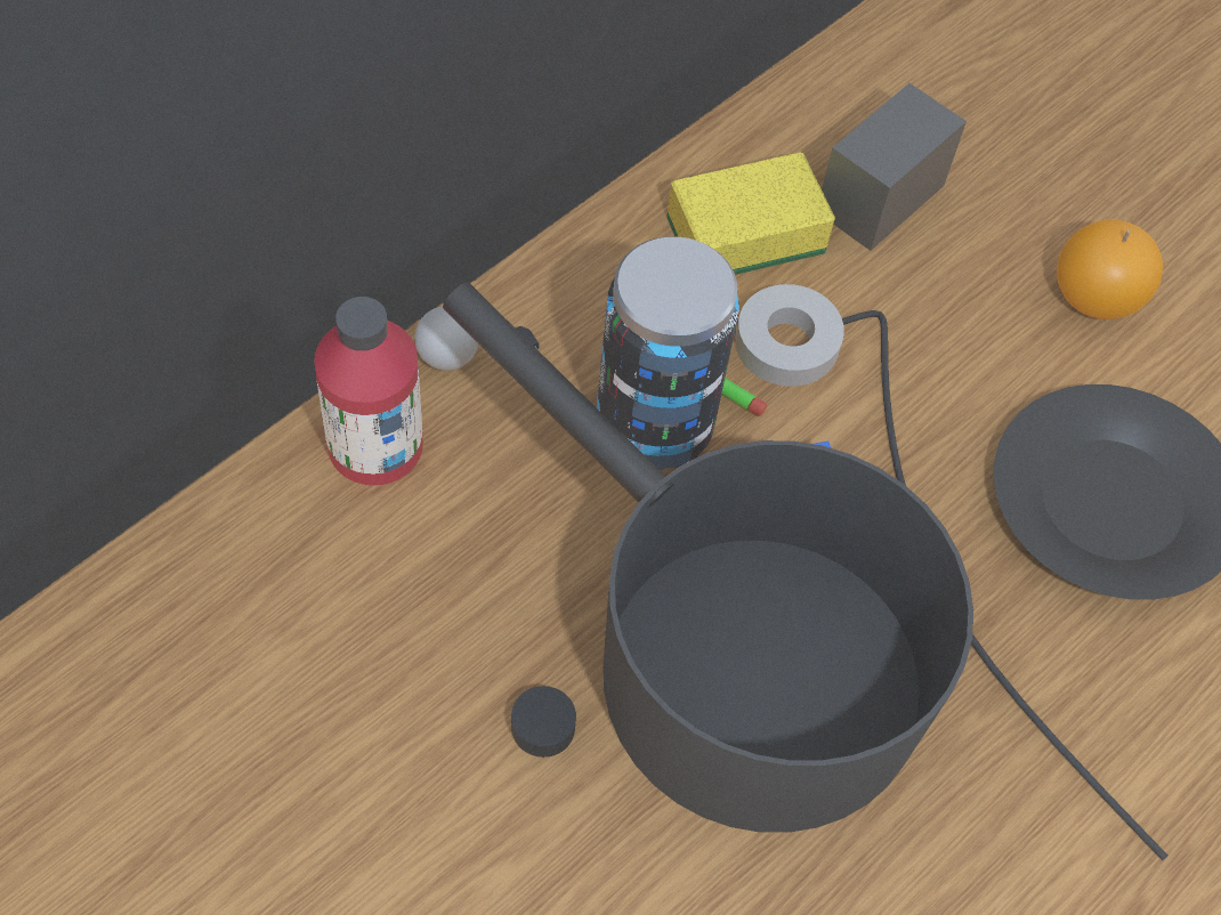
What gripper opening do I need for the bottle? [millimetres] 60
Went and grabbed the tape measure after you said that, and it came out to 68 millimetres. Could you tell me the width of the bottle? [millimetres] 68
